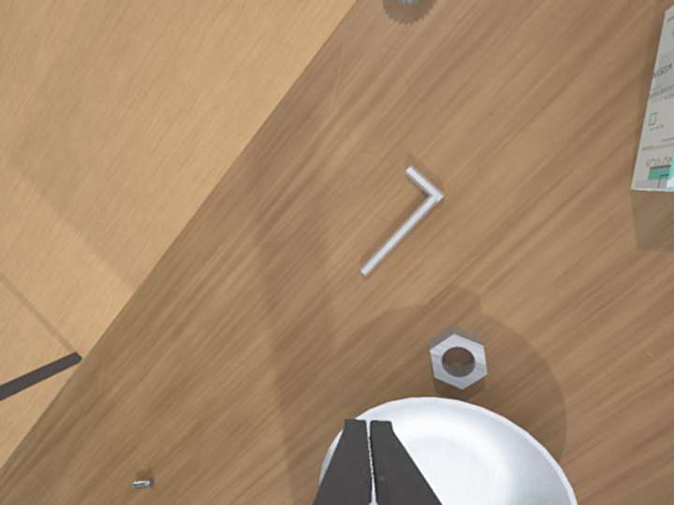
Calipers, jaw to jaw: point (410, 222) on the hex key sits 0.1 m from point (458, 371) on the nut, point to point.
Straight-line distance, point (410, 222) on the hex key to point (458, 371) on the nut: 0.1 m.
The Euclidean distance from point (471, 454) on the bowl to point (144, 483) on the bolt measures 0.28 m.
